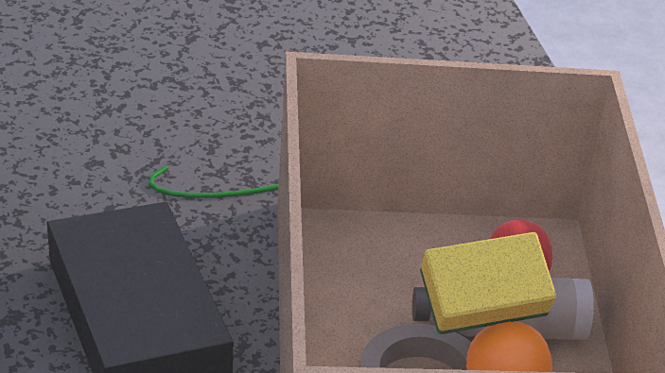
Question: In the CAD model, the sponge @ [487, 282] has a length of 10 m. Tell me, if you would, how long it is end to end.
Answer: About 10 centimetres, going by the photo. Is 10 m a typo?

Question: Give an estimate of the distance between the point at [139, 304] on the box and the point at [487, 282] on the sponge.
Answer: 29 centimetres

